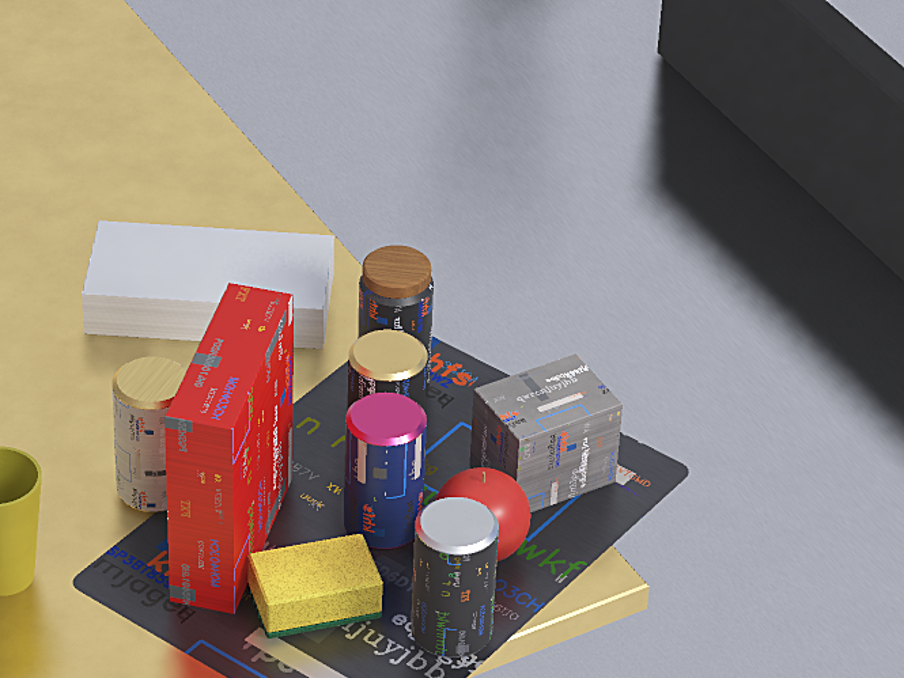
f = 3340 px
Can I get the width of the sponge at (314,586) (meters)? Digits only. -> 0.07
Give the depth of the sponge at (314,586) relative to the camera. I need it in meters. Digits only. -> 2.68
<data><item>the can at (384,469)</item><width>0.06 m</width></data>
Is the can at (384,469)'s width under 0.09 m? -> Yes
